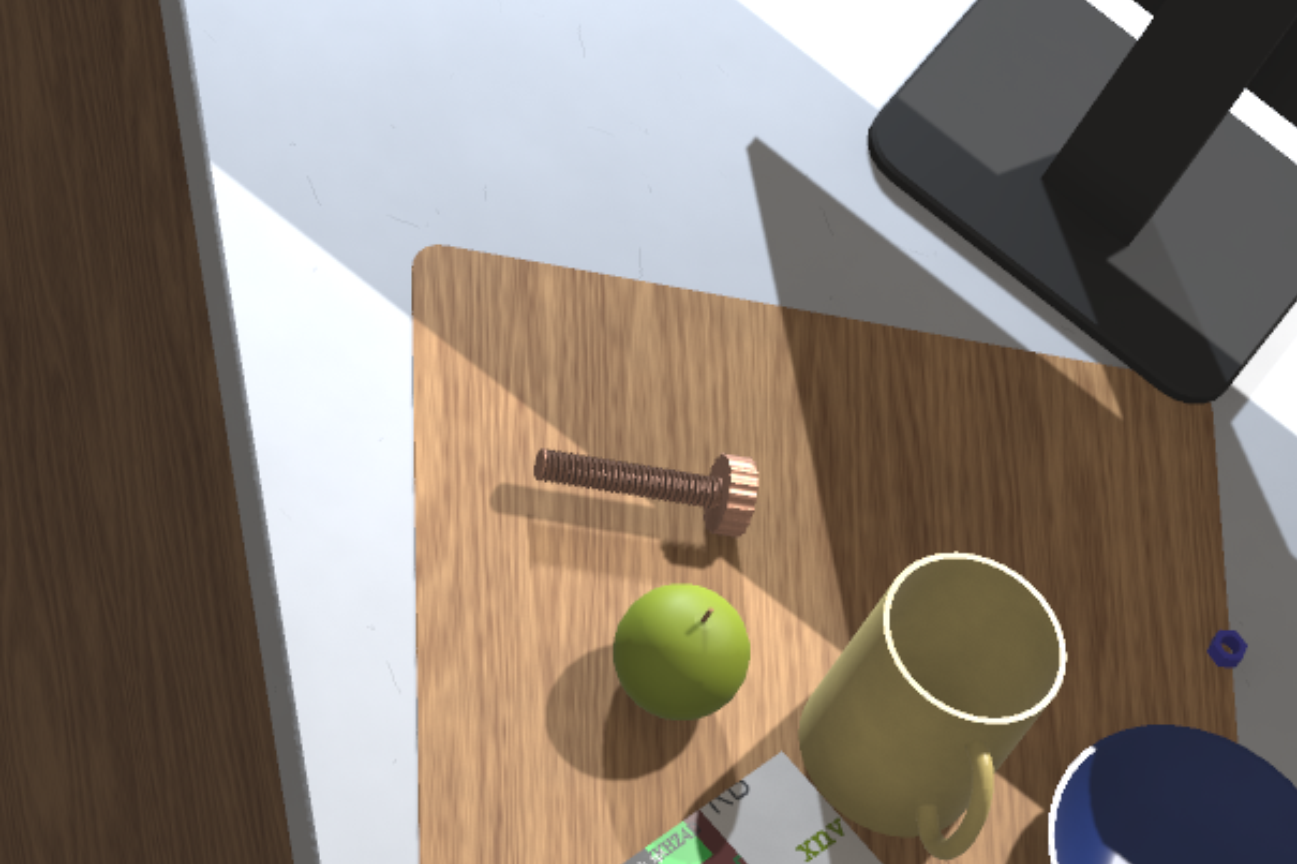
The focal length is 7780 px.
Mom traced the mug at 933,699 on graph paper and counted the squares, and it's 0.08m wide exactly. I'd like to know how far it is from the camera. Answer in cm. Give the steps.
Physical size ≈ 8.0 cm (as stated)
Opposite edges: (846, 648), (1017, 742)
Size in pixels = sqrt((1017 - 846)^2 + (742 - 648)^2) = 195 px
Distance from the camera = focal length * physical size / size in pixels = 7780 * 8.0 / 195 = 319.2 cm
